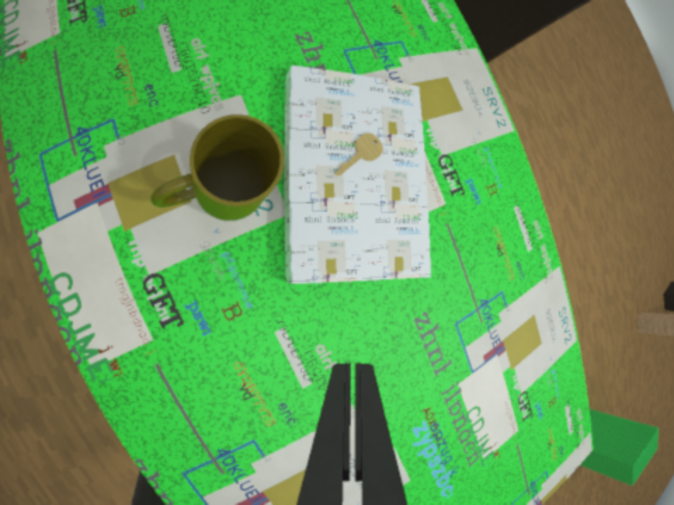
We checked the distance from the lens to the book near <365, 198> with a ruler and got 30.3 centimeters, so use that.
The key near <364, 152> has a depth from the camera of 30.1 centimeters.
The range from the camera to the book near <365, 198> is 30.3 centimeters.
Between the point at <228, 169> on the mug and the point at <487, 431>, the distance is 38 centimeters.
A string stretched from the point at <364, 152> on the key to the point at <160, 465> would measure 31.5 centimeters.
